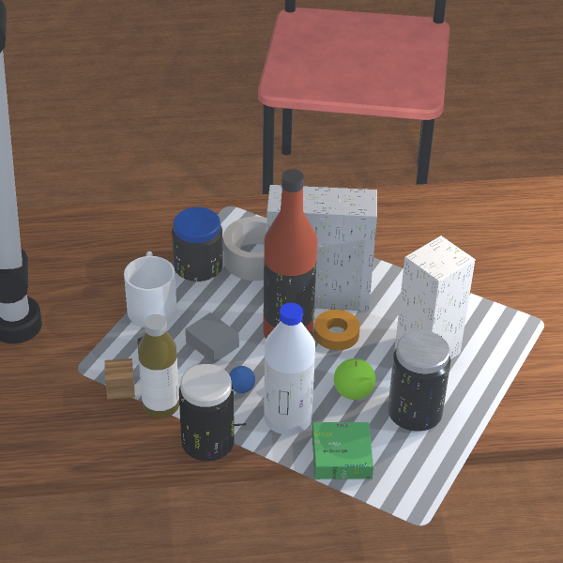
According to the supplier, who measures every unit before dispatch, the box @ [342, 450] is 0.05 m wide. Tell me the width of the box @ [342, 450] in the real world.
0.05 m.
